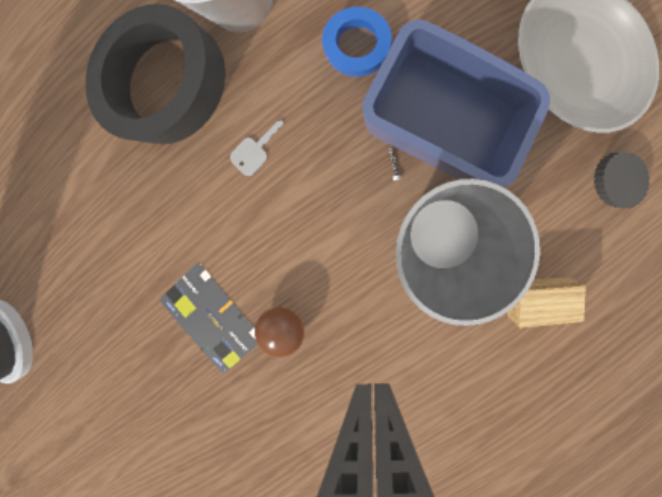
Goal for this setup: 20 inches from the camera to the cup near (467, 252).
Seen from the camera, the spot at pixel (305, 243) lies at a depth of 14.4 inches.
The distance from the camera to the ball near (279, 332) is 13.3 inches.
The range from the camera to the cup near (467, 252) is 13.8 inches.
